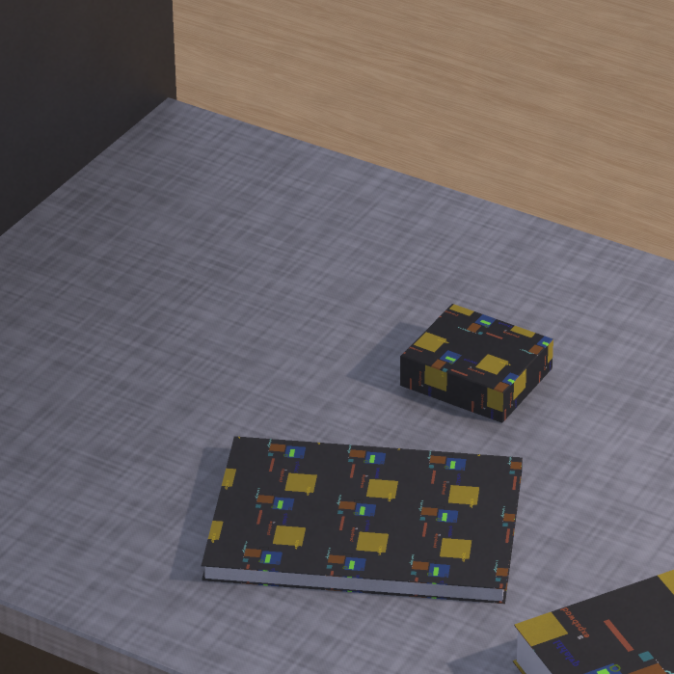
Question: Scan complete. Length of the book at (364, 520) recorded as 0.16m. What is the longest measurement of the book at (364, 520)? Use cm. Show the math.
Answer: Real size ≈ 16.0 cm (given)
Answer: 16.0 cm
